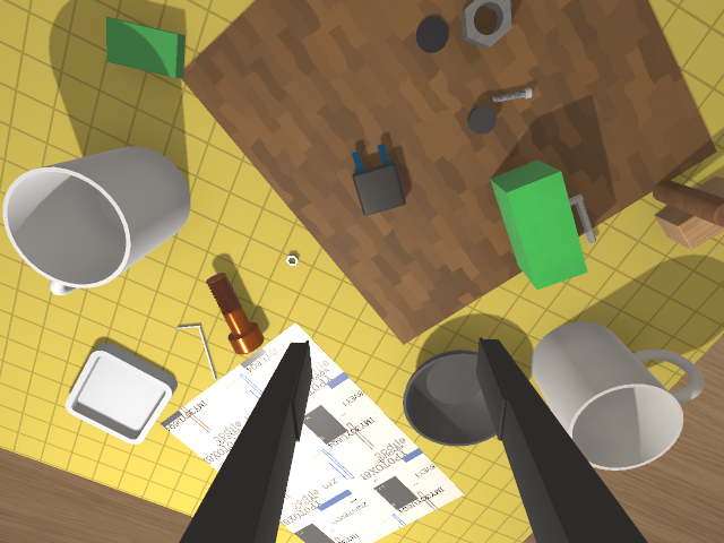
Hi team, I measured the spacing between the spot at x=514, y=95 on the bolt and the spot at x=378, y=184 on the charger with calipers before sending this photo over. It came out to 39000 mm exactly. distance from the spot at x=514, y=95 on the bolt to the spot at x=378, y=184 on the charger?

It looks closer to 127 mm, so I'd double-check that 39000 mm.

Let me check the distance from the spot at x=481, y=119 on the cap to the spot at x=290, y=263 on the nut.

About 208 mm.

